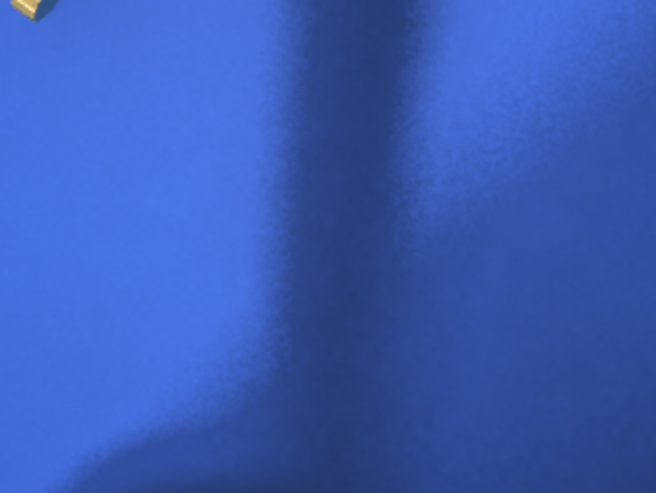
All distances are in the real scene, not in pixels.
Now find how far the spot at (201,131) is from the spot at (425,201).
0.028 m.
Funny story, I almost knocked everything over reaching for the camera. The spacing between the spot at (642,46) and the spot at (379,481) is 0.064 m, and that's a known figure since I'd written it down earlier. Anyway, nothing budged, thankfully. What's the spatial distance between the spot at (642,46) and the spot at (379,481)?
0.064 m.
